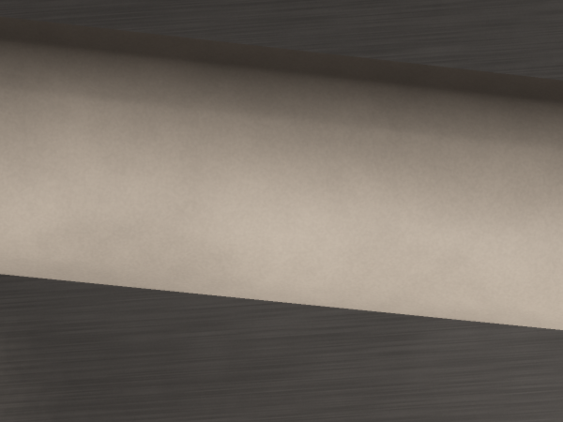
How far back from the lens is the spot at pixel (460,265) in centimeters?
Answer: 58.8 cm.
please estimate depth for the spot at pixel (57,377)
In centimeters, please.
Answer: 109.4 cm.
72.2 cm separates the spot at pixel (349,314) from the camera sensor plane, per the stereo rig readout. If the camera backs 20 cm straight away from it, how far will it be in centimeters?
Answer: 92.2 cm.
